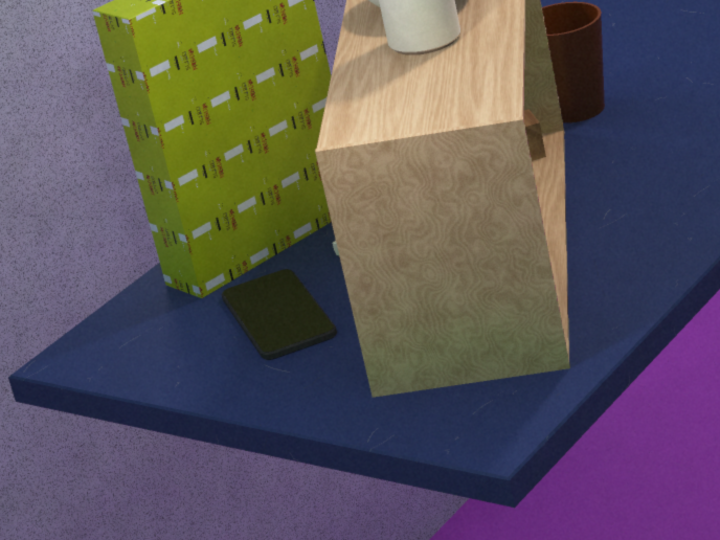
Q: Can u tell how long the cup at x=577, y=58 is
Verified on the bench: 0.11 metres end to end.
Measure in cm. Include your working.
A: Actual size ≈ 11.0 cm (your figure)
So the length is 11.0 cm.
